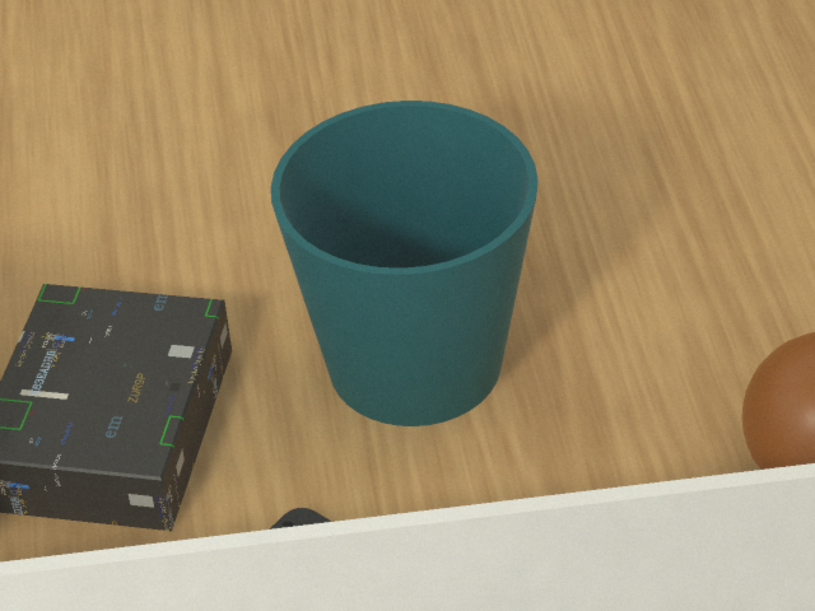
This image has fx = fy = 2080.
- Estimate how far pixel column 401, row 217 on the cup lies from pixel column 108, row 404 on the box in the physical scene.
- approximately 125 millimetres
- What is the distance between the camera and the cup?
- approximately 740 millimetres
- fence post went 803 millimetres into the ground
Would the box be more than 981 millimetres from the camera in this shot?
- no
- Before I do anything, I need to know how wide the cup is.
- approximately 80 millimetres
